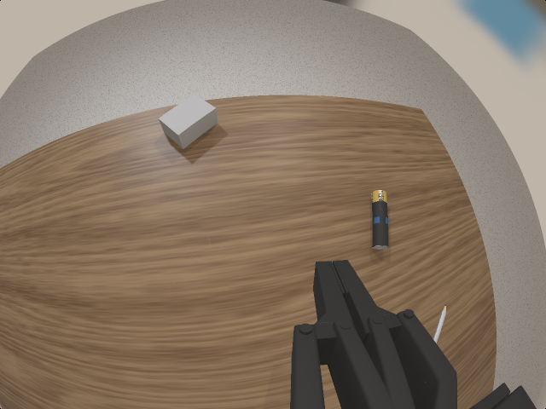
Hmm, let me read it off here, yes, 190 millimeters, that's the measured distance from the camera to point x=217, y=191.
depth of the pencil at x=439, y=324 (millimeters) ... 159
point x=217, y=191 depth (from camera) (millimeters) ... 190
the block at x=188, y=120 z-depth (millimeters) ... 190
